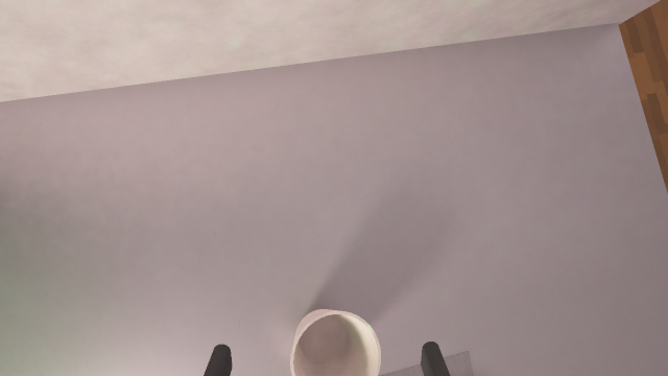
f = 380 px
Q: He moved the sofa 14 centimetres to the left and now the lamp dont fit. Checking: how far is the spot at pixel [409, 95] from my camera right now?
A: Around 51.3 centimetres.
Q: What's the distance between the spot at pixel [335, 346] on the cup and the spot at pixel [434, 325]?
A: About 12.9 centimetres.
